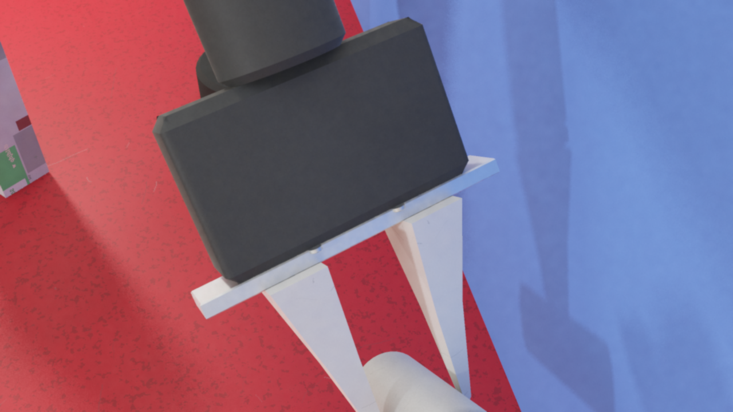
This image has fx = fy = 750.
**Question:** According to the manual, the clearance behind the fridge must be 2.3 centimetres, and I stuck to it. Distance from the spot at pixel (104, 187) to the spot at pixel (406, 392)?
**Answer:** Roughly 34 centimetres.

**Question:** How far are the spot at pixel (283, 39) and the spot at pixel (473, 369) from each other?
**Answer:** It comes to 26 centimetres.

